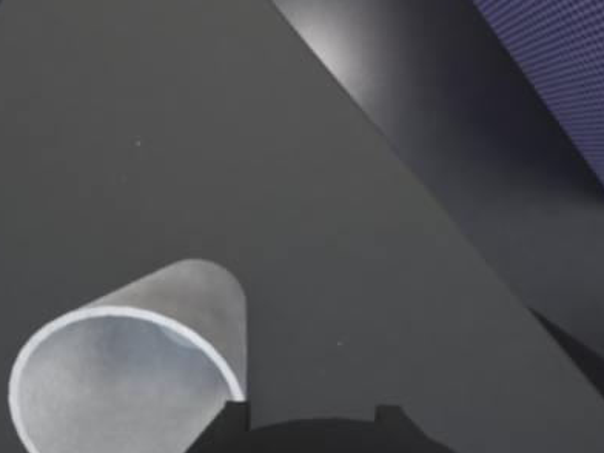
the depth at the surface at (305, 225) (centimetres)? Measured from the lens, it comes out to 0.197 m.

19.7 cm.

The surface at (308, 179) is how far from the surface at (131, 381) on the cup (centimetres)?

11.9 cm.

